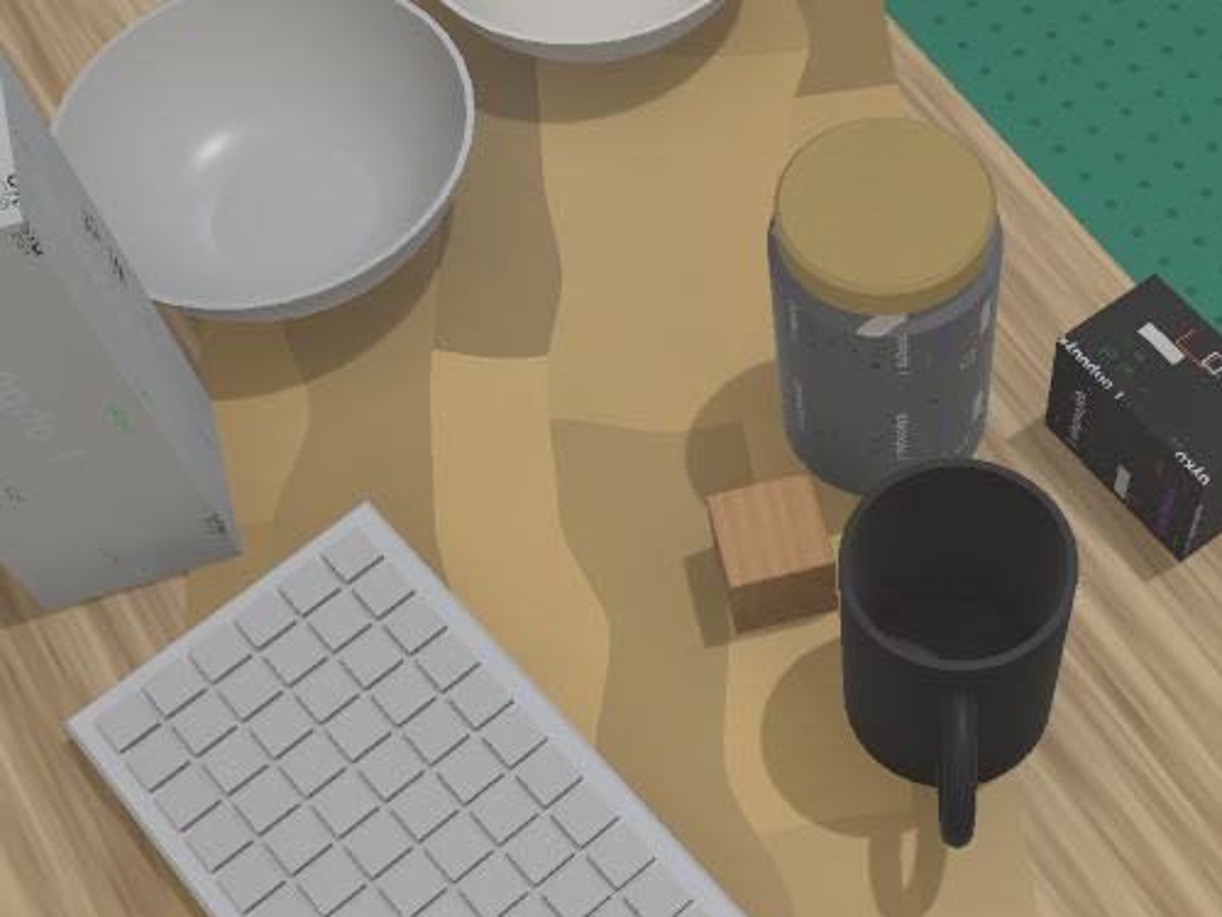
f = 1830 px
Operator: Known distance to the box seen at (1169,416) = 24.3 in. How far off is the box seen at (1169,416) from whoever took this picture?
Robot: 24.3 in
